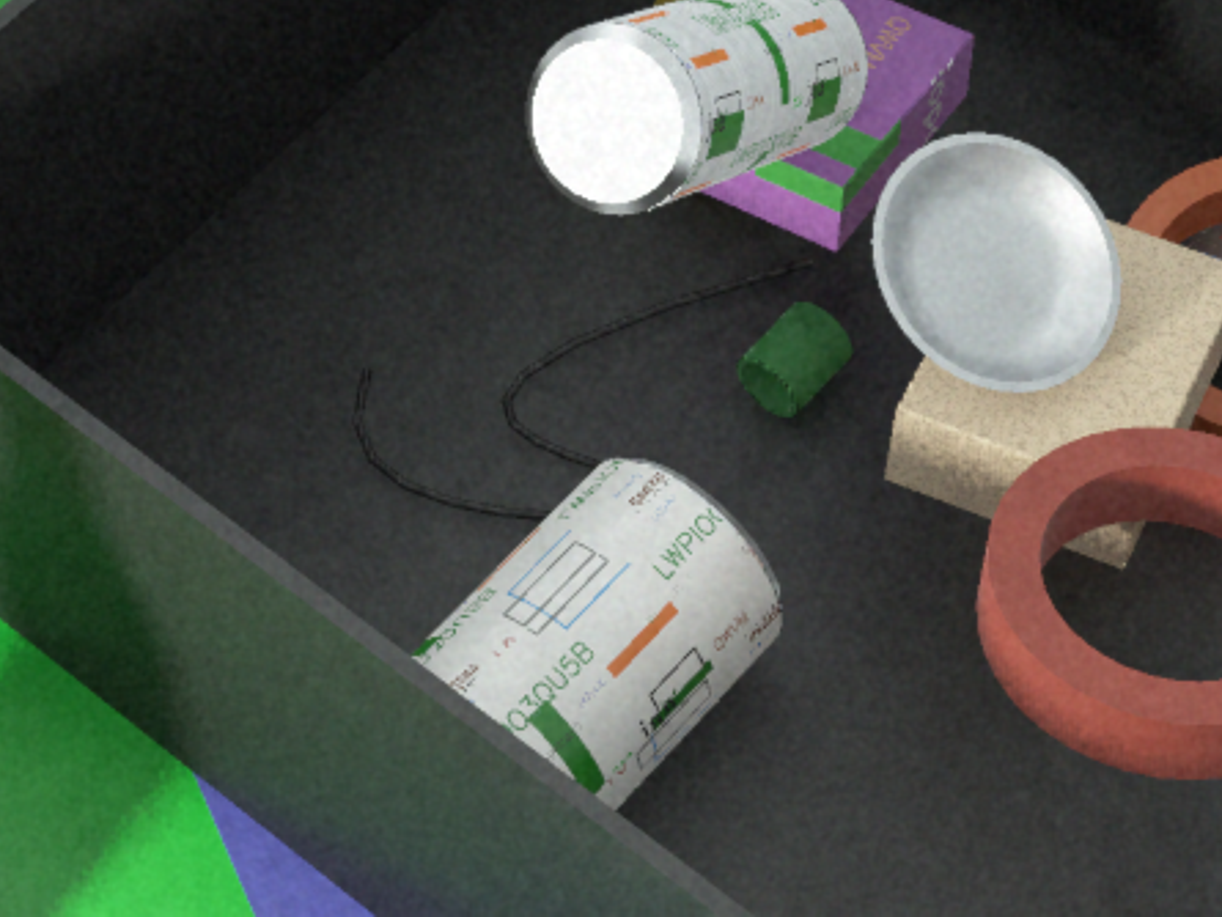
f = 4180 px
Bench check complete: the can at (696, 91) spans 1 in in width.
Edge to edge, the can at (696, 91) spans 1 in.
